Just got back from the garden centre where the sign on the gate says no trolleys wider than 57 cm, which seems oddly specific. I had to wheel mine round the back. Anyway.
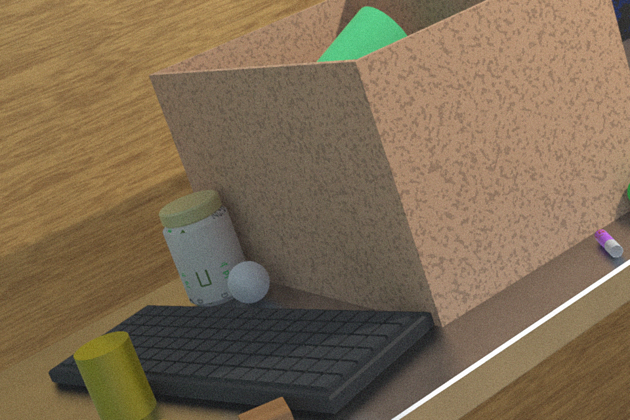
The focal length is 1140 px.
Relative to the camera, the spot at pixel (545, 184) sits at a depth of 93.4 cm.
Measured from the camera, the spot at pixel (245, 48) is 120.1 cm away.
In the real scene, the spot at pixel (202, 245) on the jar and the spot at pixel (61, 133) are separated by 38.1 cm, point to point.
